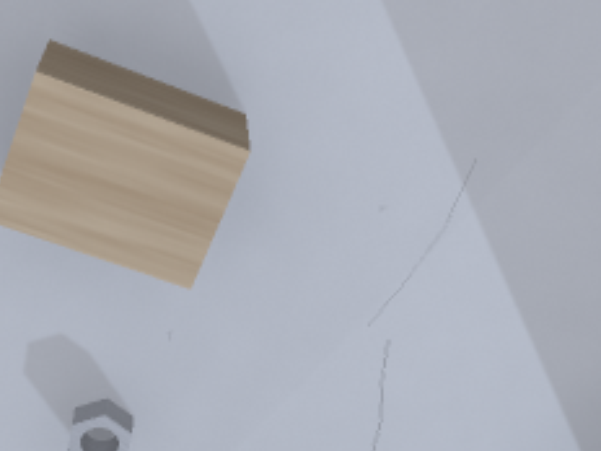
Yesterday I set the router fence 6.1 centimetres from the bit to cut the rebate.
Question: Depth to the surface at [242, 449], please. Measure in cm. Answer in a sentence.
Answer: I'd estimate 24.6 cm.

